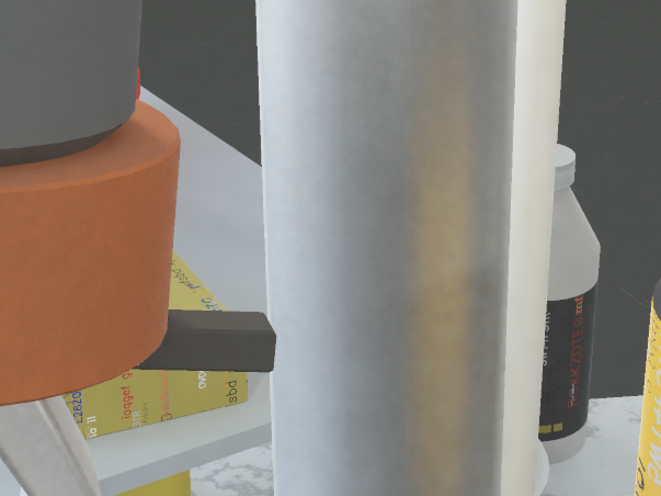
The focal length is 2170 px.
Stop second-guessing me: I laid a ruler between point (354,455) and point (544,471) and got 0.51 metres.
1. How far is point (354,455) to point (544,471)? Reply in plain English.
Straight line: 0.51 metres.
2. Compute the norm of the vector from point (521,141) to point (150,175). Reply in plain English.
0.518 metres
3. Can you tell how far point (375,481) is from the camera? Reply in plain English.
0.575 metres from the camera.
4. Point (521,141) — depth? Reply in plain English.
It's 0.775 metres away.
